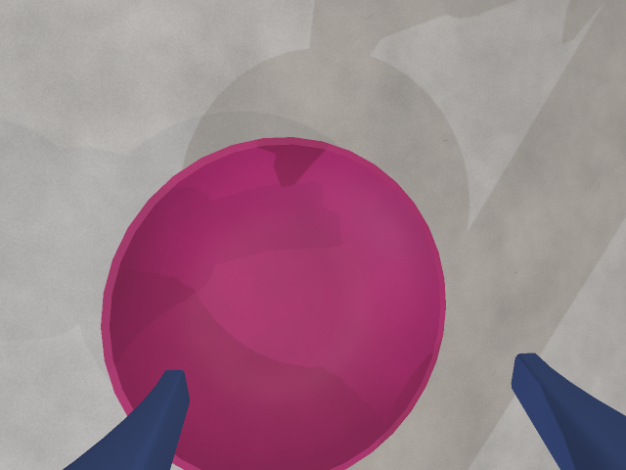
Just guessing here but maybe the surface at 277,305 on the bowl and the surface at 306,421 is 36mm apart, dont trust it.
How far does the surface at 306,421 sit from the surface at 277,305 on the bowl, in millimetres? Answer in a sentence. The surface at 277,305 on the bowl and the surface at 306,421 are 55mm apart.
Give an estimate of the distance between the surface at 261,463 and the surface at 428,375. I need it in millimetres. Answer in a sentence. The Euclidean distance from the surface at 261,463 to the surface at 428,375 measures 84mm.
